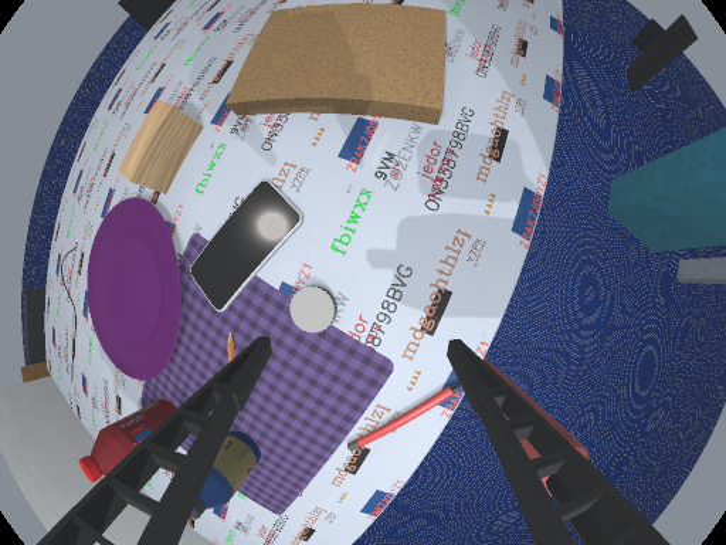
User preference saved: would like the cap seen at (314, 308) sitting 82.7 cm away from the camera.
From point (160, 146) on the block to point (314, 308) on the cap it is 27.5 cm.
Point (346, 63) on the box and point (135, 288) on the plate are 40.2 cm apart.
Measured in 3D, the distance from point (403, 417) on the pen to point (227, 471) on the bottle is 19.9 cm.
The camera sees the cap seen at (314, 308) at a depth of 25.3 cm.
